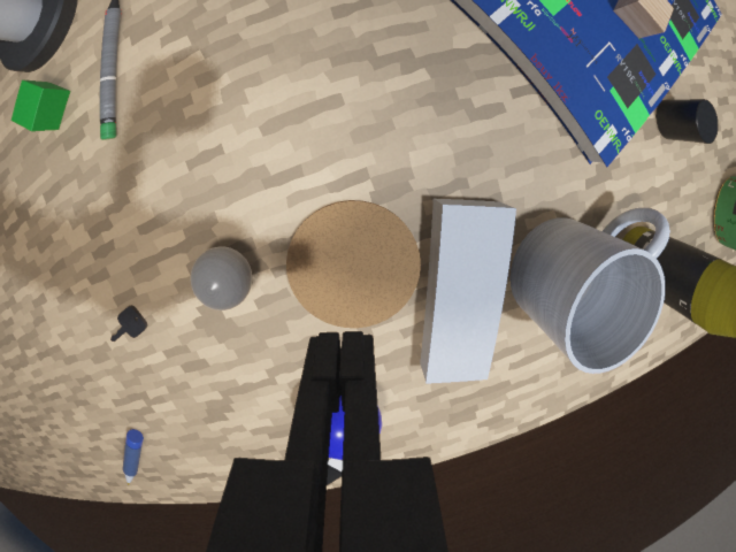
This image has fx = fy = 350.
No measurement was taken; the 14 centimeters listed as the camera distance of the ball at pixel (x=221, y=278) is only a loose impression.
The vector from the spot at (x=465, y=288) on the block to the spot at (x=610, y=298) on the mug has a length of 12 centimeters.
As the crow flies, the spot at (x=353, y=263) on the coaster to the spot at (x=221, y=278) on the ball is 8 centimeters.
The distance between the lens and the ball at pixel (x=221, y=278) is 19 centimeters.
